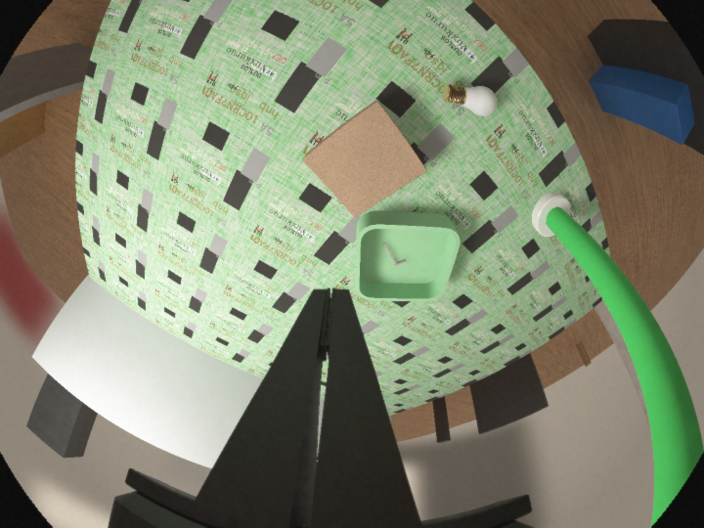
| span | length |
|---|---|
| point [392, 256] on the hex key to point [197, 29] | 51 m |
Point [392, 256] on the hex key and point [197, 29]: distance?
About 51.1 cm, going by the photo. Is 51 m a typo?
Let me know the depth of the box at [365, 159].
29.3 cm.
